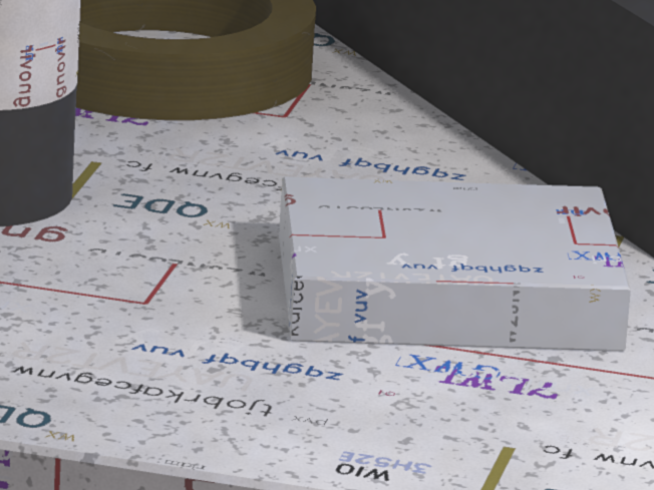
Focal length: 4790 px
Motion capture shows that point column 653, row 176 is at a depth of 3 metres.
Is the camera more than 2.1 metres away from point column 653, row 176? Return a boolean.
true

